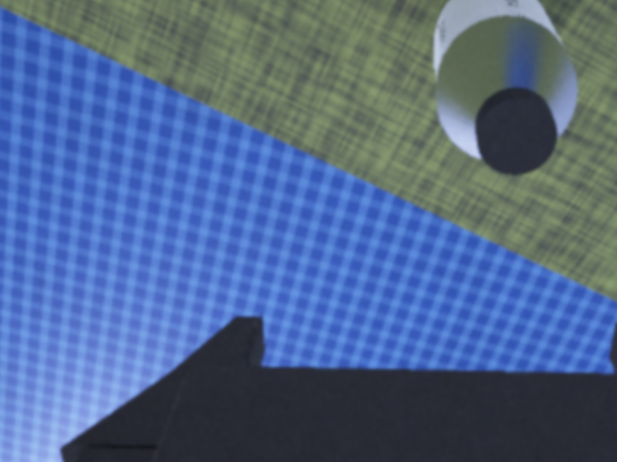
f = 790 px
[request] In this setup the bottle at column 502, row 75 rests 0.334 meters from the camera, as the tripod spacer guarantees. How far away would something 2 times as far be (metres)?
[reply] 0.668
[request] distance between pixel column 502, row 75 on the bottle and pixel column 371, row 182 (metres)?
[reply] 0.199
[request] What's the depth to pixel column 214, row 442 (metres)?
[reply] 0.105
